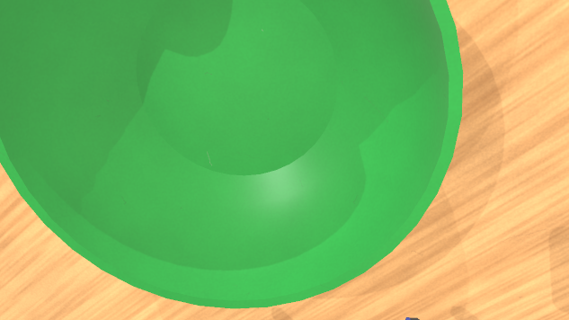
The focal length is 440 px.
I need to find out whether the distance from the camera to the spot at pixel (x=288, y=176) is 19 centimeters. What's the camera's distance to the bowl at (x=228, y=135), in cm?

14.3 centimeters

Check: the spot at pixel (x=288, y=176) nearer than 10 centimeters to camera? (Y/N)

N

